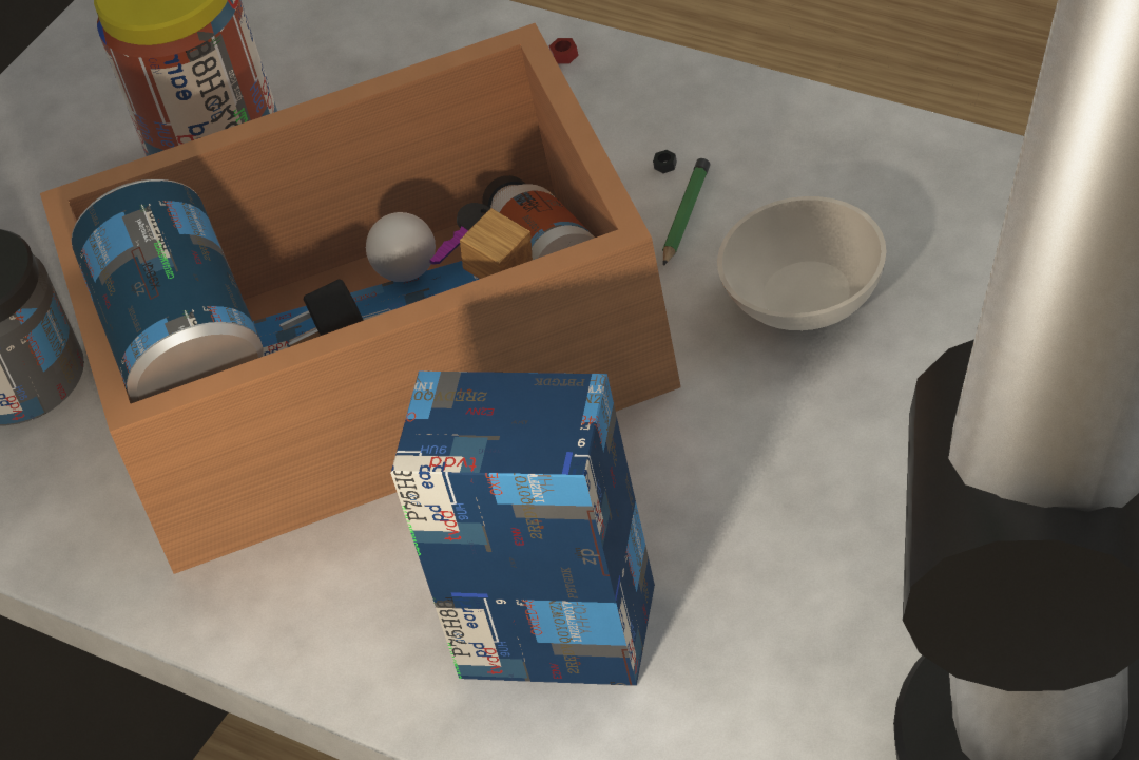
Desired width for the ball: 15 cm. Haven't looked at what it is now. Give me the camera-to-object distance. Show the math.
Real size ≈ 3.9 cm
Edge pixels: (366, 247), (435, 247)
Size in the image = 435 − 366 = 69 px
Focal length ≈ 2550 px
Depth = focal length × real size ÷ size in the image = 2550 × 3.9 ÷ 69 = 144.1 cm
